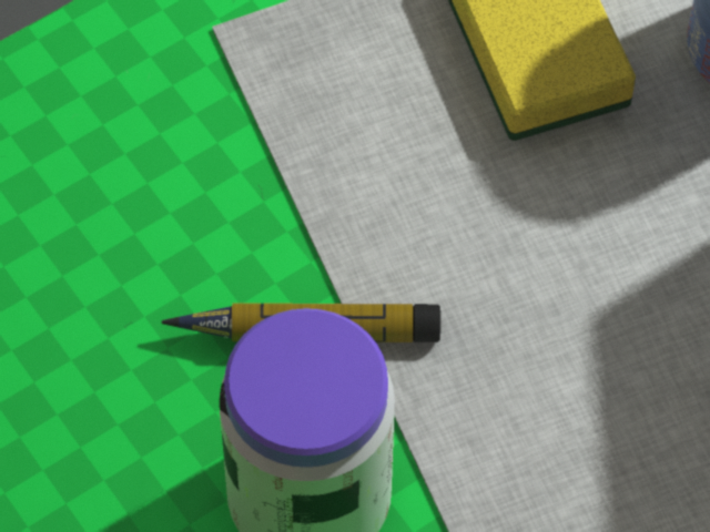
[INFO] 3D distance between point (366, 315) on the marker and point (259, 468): 0.138 m
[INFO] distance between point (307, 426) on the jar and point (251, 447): 0.026 m
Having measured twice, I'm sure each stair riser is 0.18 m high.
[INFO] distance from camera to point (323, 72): 1.282 m
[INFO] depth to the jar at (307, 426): 1.07 m
